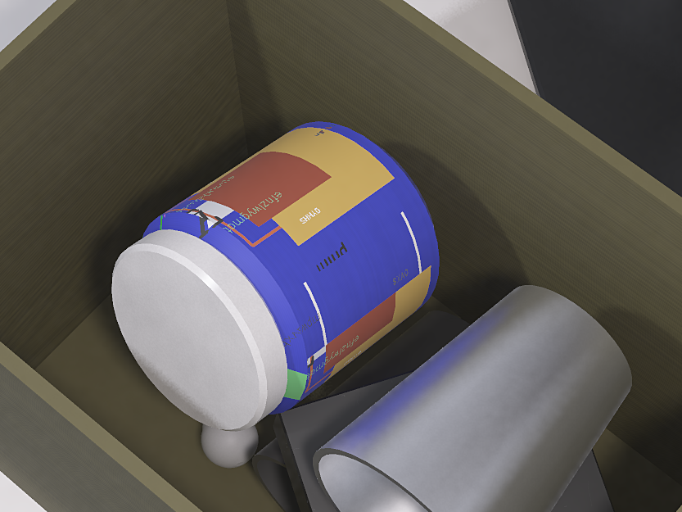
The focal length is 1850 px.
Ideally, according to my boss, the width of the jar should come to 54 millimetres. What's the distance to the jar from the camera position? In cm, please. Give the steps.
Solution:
True size: about 8.6 cm
Opposite edges: (215, 179), (339, 370)
Size in pixels = sqrt((339 - 215)^2 + (370 - 179)^2) = 228 px
Depth = focal length * true size / size in pixels = 1850 * 8.6 / 228 = 69.8 cm
